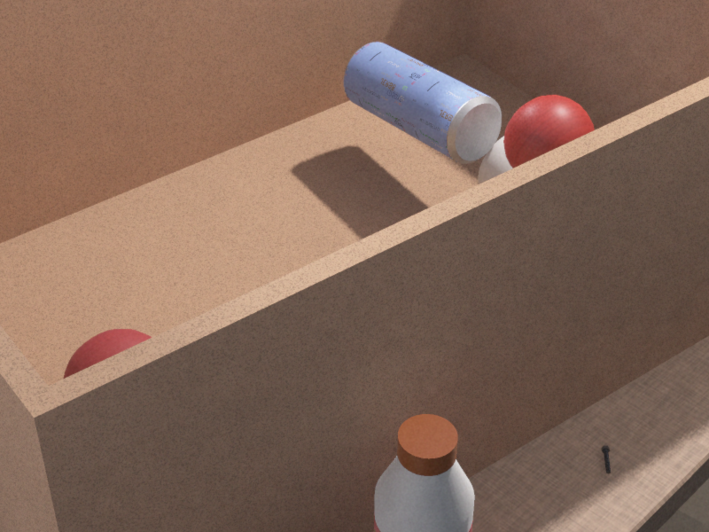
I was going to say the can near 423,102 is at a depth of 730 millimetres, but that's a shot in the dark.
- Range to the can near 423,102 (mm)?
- About 991mm.
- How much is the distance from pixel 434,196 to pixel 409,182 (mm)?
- About 27mm.
